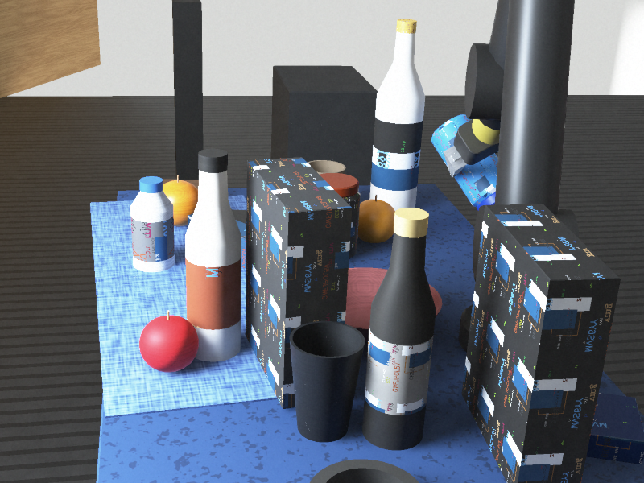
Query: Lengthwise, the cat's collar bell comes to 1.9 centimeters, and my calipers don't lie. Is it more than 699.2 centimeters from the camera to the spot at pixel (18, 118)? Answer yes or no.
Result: no
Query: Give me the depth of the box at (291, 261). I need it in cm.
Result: 83
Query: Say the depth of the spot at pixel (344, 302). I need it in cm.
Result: 86.6
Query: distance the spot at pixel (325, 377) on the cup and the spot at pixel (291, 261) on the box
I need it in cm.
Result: 11.3
